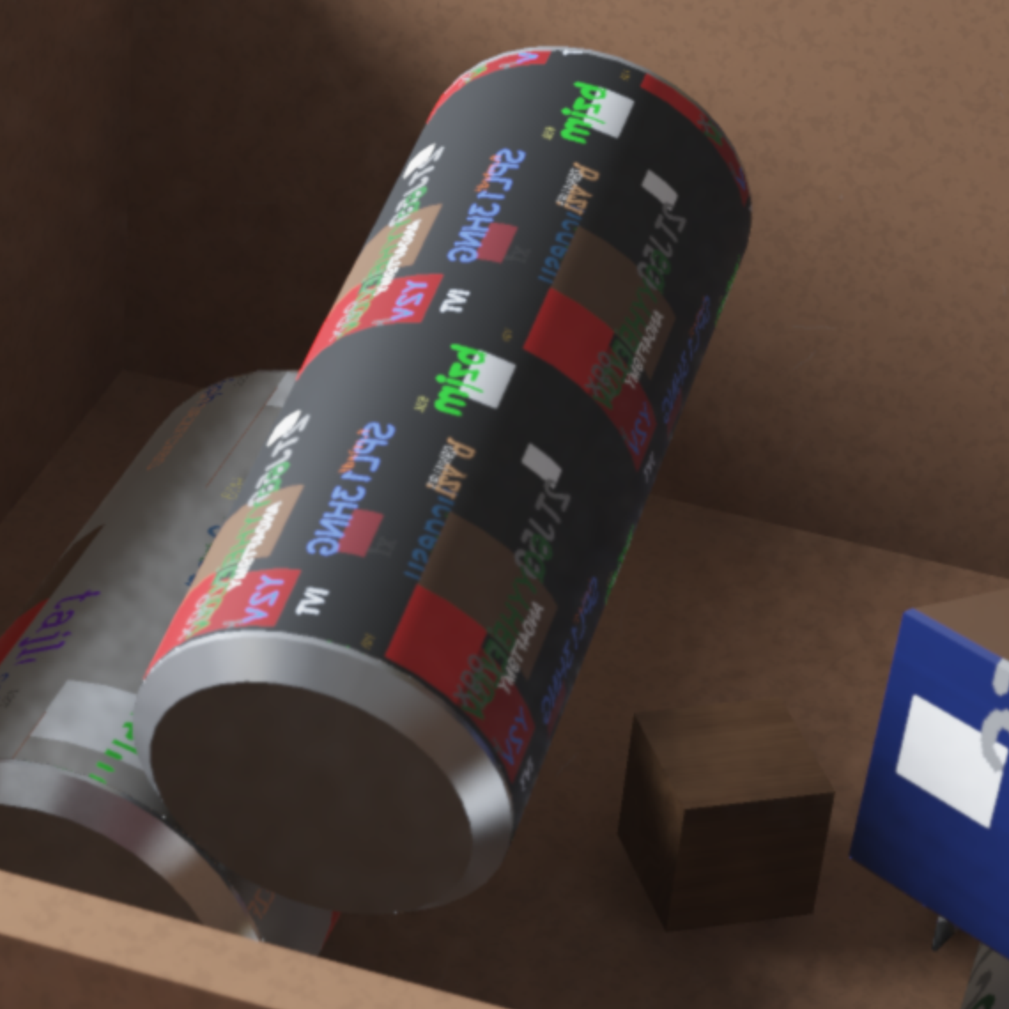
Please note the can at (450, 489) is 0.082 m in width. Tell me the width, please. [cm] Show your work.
Real size = 8.2 cm, as given
Answer: 8.2 cm
